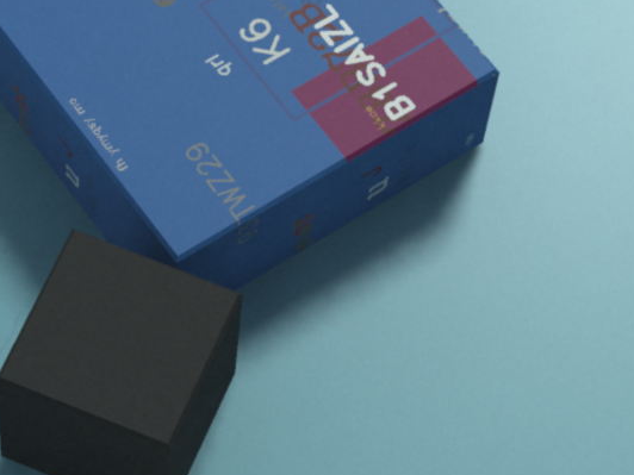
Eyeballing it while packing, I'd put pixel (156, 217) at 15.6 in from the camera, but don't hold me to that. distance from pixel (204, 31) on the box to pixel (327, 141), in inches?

1.3 in

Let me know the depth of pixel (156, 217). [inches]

20.4 in

